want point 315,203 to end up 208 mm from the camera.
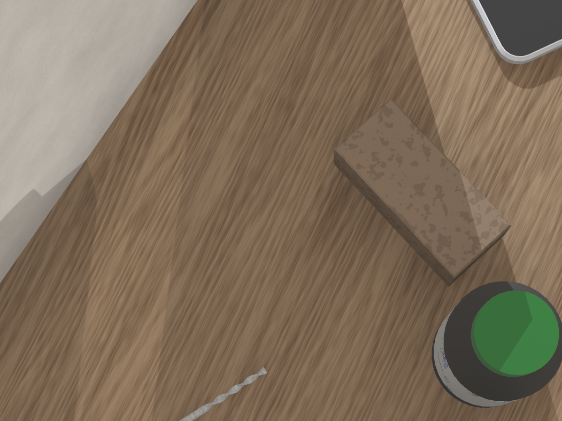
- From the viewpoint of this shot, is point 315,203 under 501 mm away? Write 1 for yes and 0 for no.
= 0
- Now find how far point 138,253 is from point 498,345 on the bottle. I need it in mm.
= 190
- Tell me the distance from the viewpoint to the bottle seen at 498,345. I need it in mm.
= 541
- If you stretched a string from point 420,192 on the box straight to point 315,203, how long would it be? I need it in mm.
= 55
